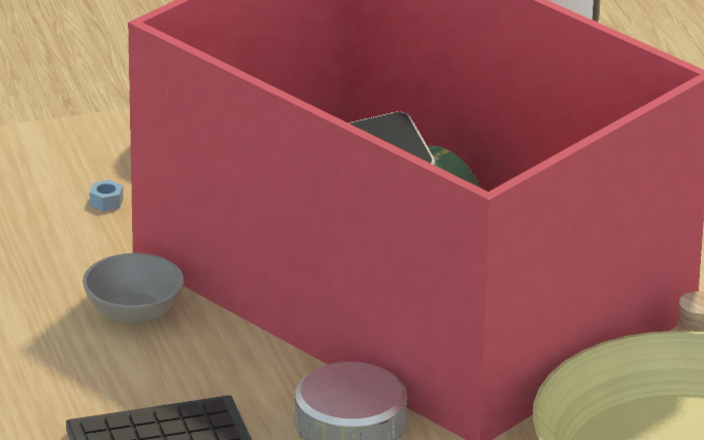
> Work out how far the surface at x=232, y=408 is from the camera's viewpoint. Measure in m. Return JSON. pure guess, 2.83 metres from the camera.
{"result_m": 2.9}
